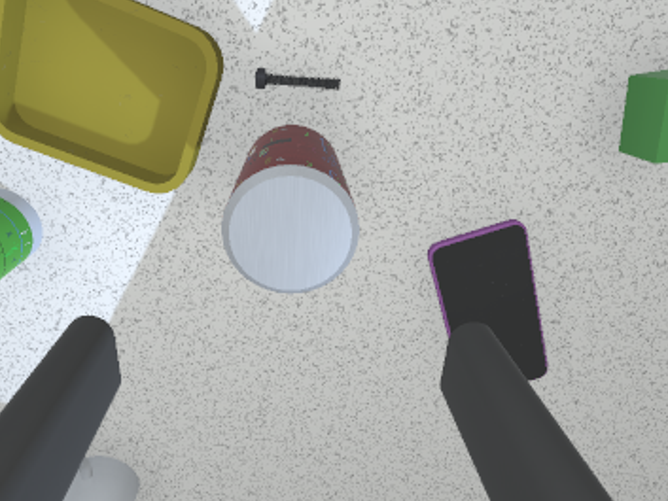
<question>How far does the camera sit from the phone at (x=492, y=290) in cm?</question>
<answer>About 37.5 centimeters</answer>
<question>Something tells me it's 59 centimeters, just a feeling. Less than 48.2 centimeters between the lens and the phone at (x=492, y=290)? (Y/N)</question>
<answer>Y</answer>
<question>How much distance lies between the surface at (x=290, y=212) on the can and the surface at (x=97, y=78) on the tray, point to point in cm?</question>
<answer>About 18 centimeters</answer>
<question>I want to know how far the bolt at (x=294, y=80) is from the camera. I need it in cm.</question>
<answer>About 30.1 centimeters</answer>
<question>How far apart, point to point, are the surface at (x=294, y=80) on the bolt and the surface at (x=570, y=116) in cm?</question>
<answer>About 18.6 centimeters</answer>
